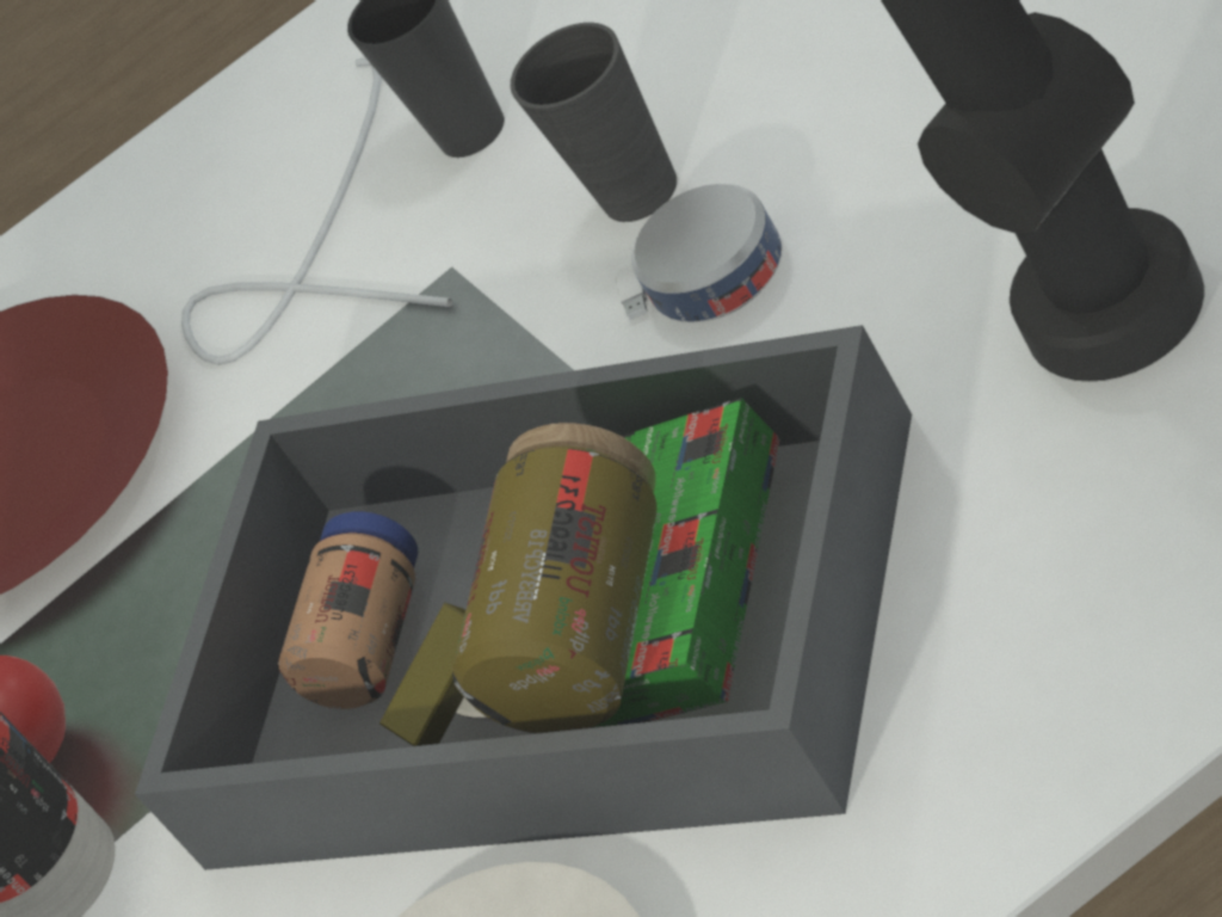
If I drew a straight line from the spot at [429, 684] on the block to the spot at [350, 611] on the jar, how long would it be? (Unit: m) 0.08
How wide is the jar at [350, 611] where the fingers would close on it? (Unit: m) 0.06
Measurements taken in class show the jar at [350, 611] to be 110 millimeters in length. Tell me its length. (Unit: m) 0.11
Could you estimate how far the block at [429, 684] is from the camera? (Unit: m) 1.69
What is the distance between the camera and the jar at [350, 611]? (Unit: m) 1.75
